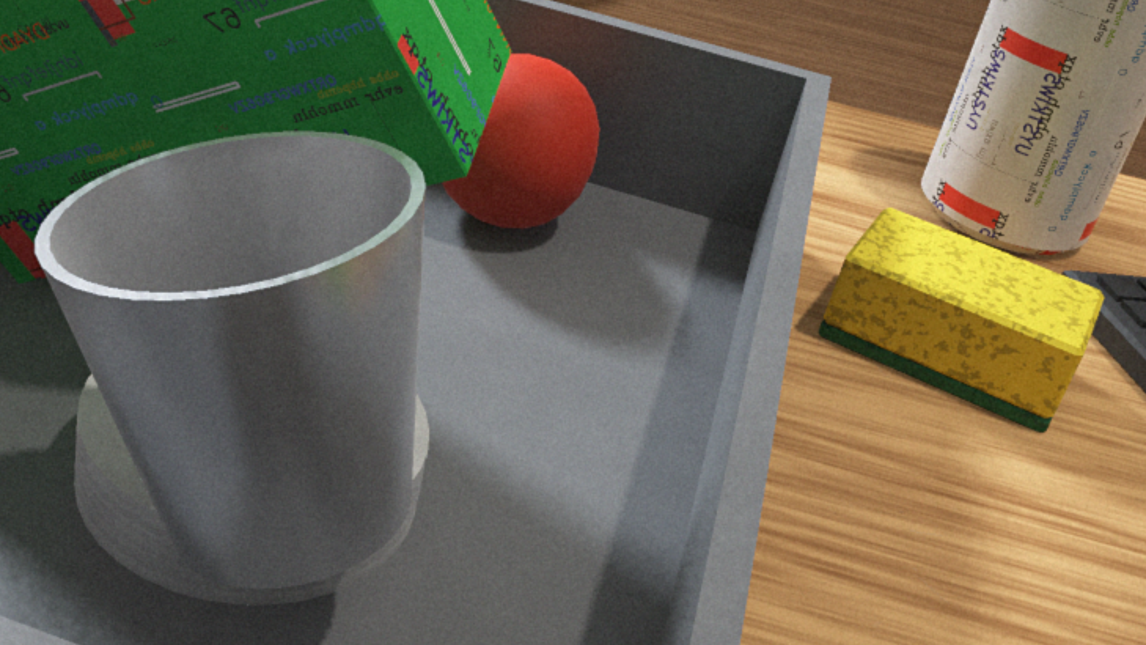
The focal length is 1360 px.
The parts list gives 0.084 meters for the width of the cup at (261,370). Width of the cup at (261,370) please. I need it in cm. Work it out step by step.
Real size ≈ 8.4 cm, as given
Answer: 8.4 cm
